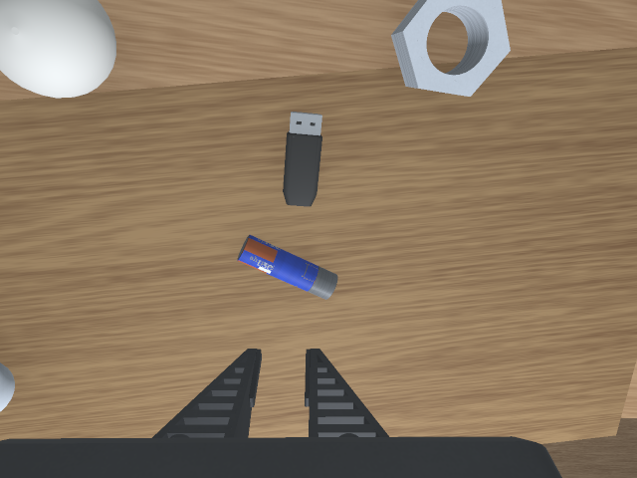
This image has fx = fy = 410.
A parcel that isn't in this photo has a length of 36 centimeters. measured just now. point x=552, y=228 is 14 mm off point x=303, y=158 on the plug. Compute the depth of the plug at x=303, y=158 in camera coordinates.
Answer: 19 centimeters
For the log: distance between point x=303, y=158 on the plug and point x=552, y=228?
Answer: About 14 centimeters, going by the photo. Is 14 mm a typo?
